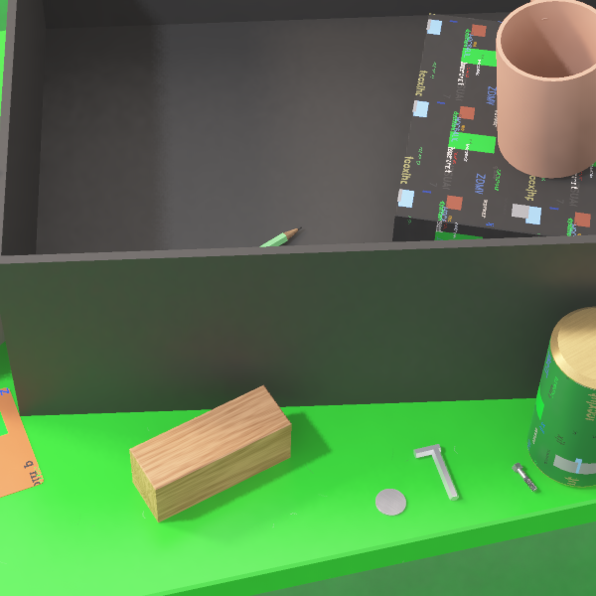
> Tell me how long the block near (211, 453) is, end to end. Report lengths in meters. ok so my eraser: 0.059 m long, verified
About 0.111 m.
